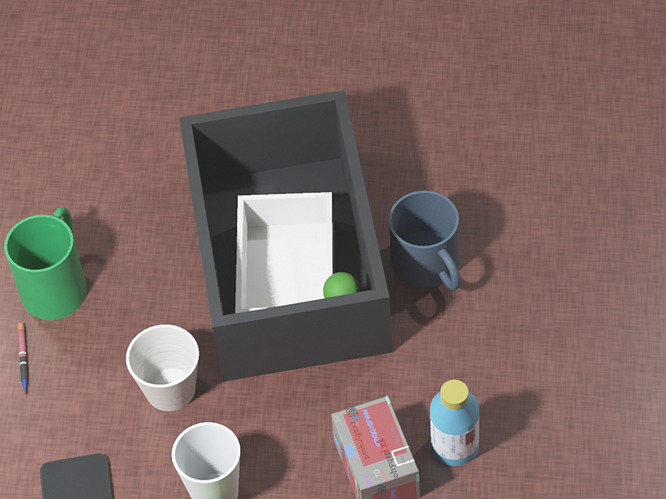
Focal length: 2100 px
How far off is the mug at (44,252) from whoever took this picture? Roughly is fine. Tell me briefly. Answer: The mug at (44,252) sits 251 centimeters from the camera.
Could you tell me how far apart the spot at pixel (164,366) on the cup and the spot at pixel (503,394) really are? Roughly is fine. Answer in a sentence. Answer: As the crow flies, the spot at pixel (164,366) on the cup to the spot at pixel (503,394) is 39 centimeters.
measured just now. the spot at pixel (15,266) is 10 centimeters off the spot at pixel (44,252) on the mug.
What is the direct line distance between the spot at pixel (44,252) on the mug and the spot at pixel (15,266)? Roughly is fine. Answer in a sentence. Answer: The spot at pixel (44,252) on the mug and the spot at pixel (15,266) are 10 centimeters apart.
